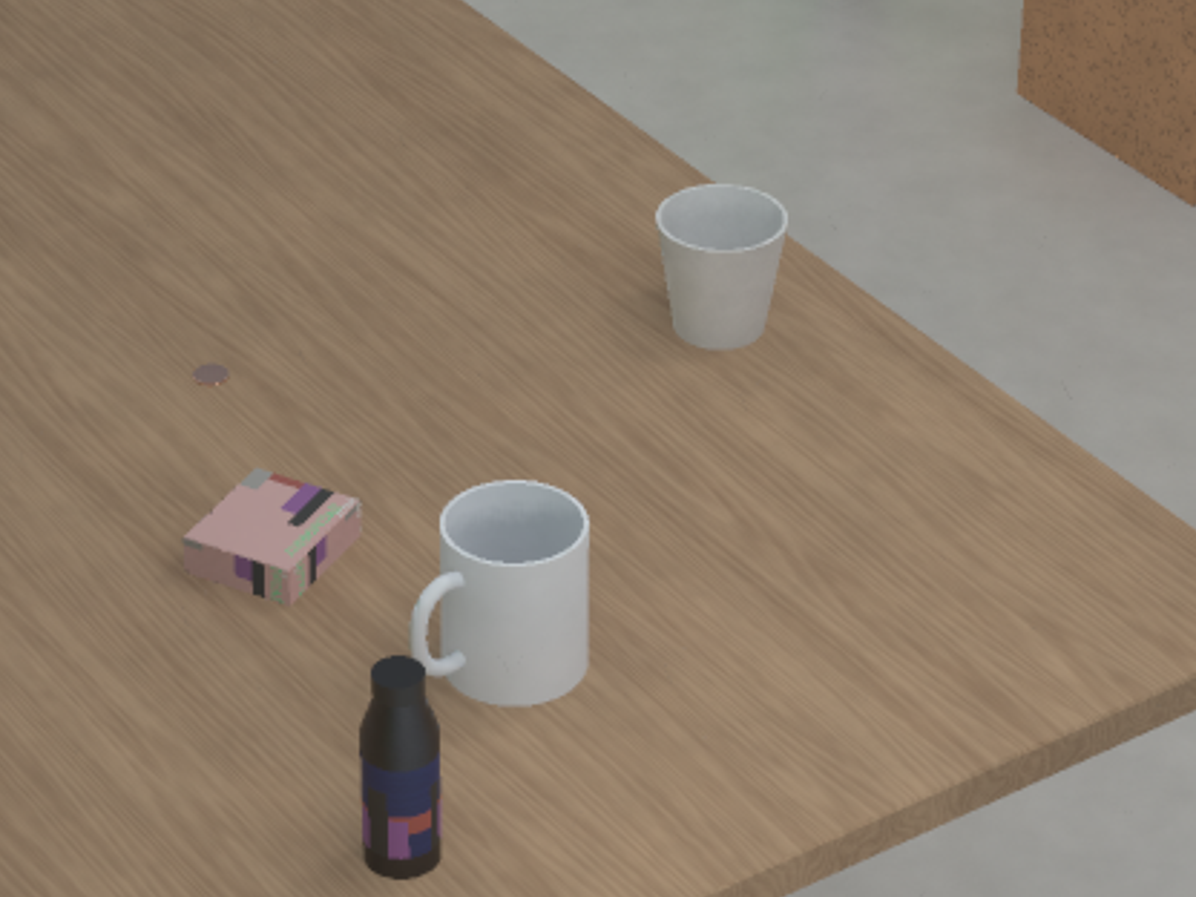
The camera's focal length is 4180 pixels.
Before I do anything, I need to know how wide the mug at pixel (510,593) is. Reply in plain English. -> About 0.1 metres.
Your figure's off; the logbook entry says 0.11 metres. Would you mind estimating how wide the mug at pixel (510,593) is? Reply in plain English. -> 0.11 metres wide.
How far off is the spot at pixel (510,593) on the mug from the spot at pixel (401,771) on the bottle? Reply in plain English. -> 0.19 metres
